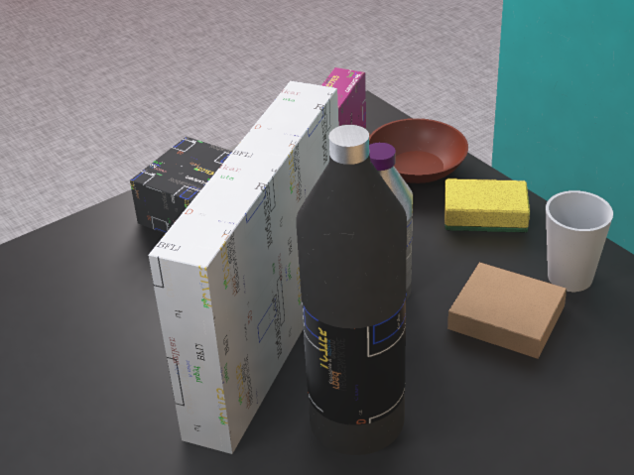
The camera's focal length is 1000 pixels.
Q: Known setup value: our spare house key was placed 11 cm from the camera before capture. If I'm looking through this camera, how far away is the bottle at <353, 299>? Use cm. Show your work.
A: Real span ≈ 8.4 cm
Edges: (301, 290), (405, 290)
Span in pixels = 405 - 301 = 104 px
Depth = focal length * real span / span in pixels = 1000 * 8.4 / 104 = 80.8 cm
